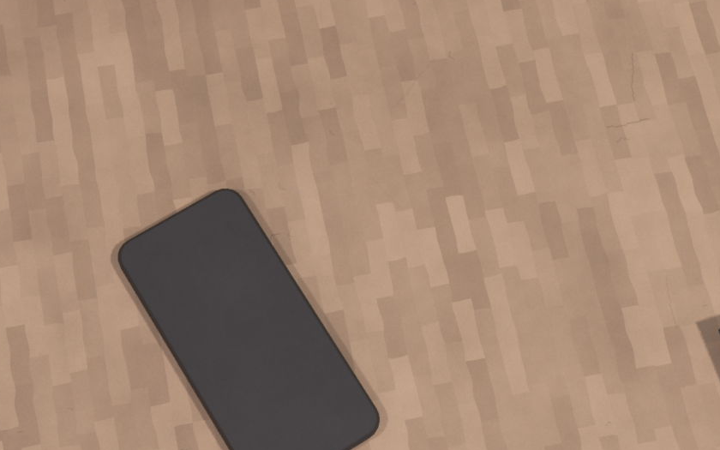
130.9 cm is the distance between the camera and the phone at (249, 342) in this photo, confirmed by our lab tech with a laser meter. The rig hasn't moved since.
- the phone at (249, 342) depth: 130.9 cm.
